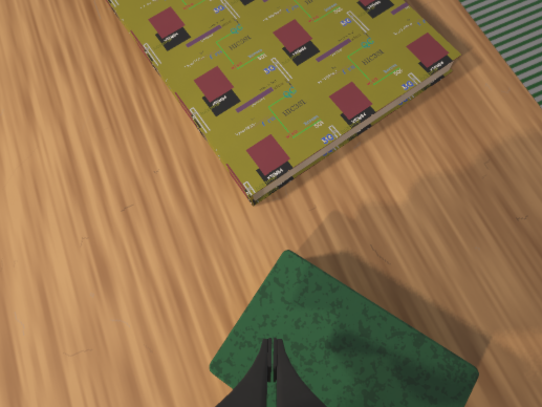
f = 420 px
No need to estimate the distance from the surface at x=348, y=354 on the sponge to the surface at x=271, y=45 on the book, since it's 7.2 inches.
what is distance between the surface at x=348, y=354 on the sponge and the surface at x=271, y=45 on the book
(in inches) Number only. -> 7.2
